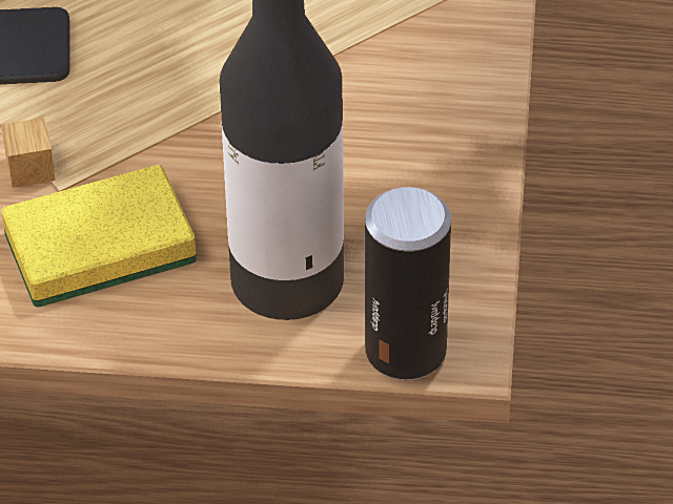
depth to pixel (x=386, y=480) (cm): 286
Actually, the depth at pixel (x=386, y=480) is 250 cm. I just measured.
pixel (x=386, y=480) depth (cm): 250
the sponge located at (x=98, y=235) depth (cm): 159
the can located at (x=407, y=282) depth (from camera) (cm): 148
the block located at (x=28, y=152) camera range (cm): 162
